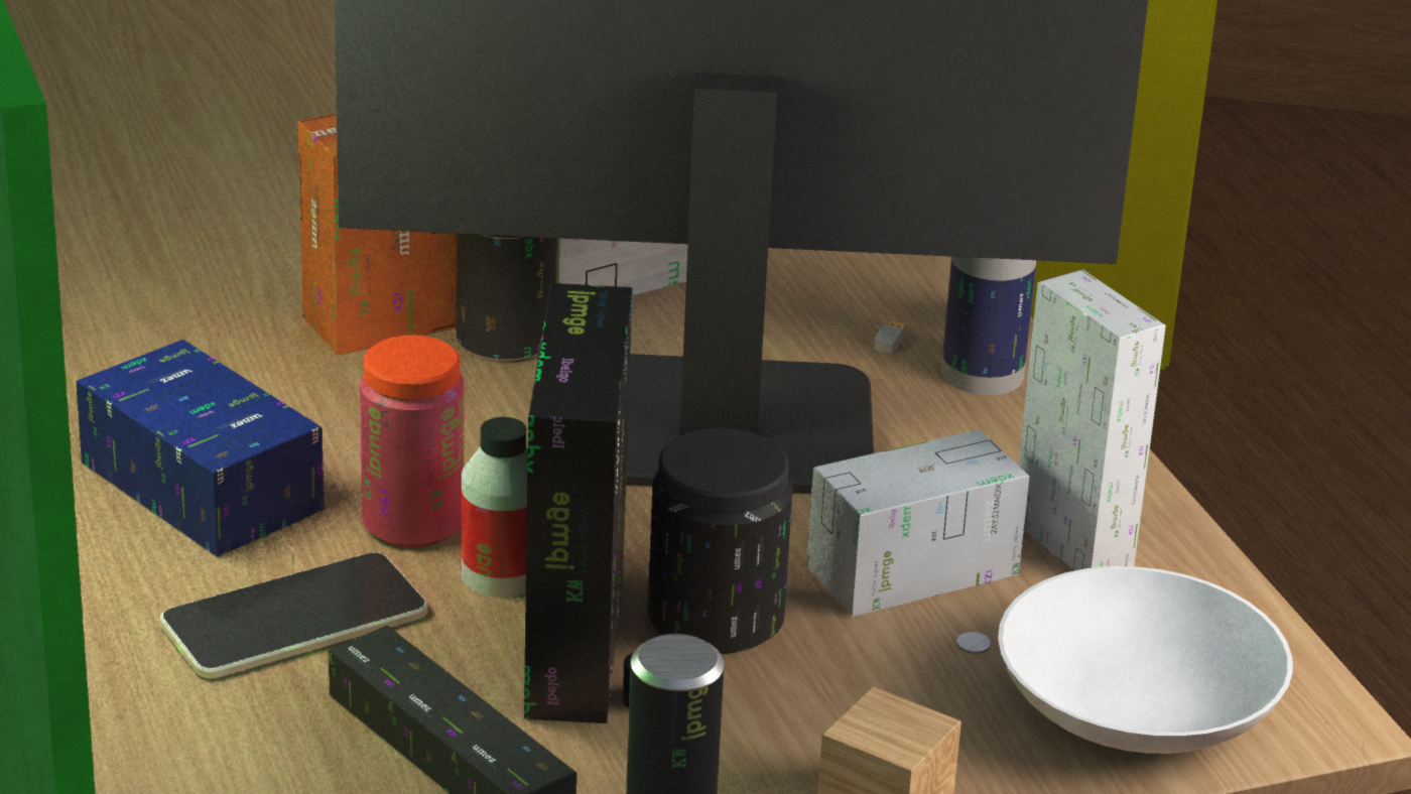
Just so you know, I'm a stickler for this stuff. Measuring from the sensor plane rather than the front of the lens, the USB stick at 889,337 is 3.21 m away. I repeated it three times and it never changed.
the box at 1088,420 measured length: 0.26 m
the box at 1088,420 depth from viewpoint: 2.8 m
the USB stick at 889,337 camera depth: 3.21 m
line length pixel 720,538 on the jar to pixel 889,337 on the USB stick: 0.59 m
